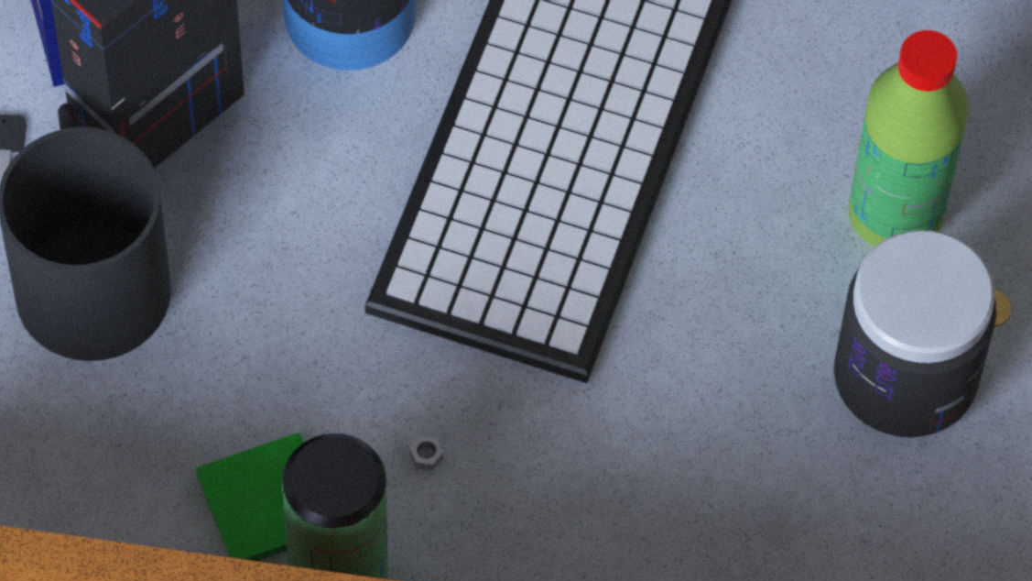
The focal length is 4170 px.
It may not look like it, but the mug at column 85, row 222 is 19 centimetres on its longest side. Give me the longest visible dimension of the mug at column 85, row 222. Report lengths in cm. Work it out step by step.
True size ≈ 19.0 cm (given)
No estimate is needed, so the answer is 19.0 cm.
